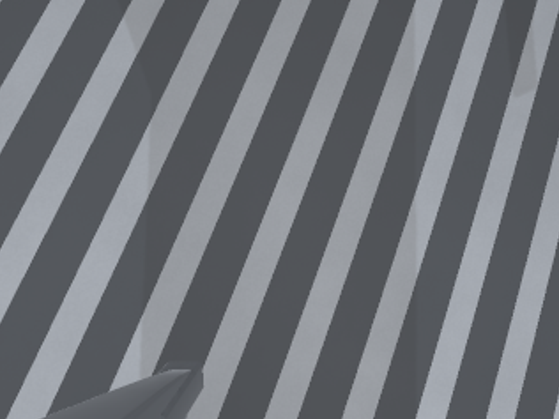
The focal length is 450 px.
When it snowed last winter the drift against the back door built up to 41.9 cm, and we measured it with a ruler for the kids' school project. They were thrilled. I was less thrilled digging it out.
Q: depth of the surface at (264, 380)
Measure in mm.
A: 125 millimetres.
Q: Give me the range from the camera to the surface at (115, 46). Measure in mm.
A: 138 millimetres.
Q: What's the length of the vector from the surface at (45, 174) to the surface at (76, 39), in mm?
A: 41 millimetres.
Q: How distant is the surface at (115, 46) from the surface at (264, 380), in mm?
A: 106 millimetres.
